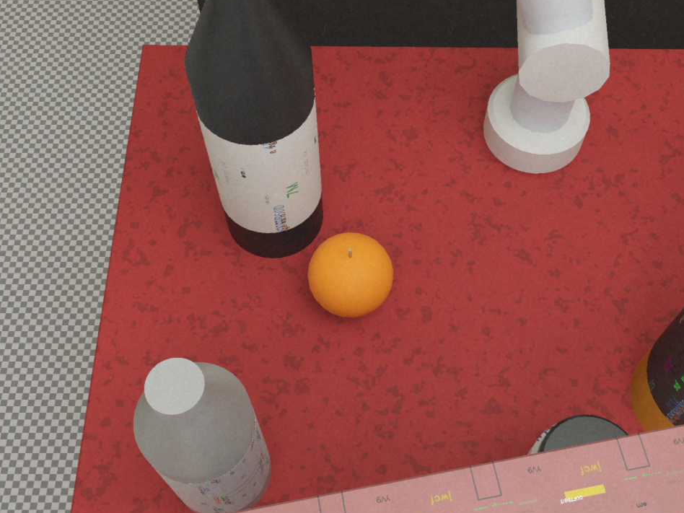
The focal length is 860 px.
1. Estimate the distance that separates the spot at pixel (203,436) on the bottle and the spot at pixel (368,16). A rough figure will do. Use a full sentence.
A string stretched from the spot at pixel (203,436) on the bottle to the spot at pixel (368,16) would measure 0.76 metres.
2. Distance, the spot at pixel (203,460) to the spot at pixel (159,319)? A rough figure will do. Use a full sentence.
The direct distance between the spot at pixel (203,460) and the spot at pixel (159,319) works out to 0.2 metres.
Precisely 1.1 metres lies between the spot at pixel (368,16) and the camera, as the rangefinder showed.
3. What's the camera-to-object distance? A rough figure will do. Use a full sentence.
The distance from the camera to the spot at pixel (368,16) is 1.1 metres.
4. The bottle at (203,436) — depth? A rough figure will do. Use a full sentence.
Along the camera's viewing axis, the bottle at (203,436) is 0.46 metres out.
